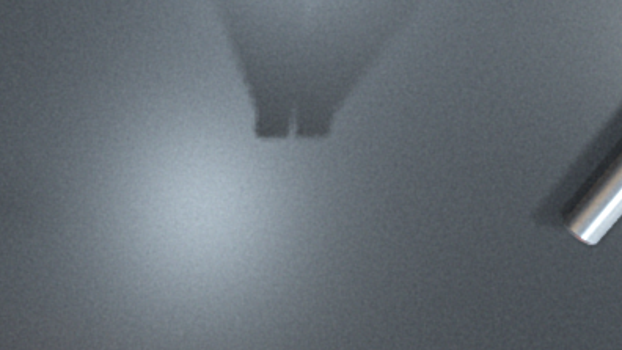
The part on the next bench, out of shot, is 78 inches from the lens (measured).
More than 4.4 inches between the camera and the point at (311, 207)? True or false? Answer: true
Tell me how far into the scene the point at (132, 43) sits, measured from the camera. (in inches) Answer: 5.6 inches
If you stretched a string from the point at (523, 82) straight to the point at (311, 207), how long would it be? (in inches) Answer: 2.4 inches
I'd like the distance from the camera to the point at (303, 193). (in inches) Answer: 6.4 inches
